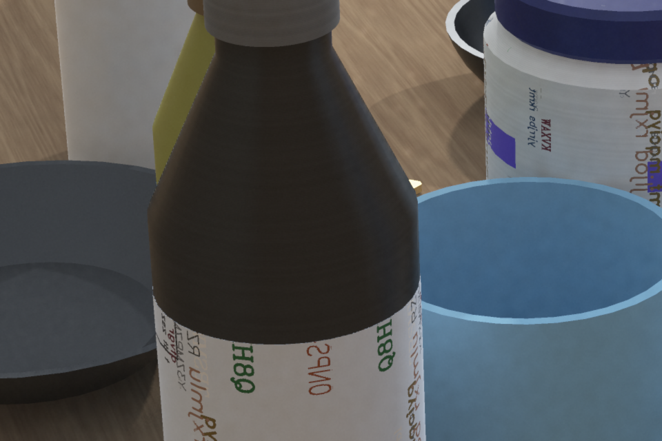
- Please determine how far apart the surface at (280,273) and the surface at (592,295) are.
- ~17.3 cm.
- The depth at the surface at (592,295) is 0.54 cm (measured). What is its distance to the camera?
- Roughly 80.3 cm. The 0.54 cm figure must have the wrong number or unit.
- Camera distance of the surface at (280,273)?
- ~65.1 cm.
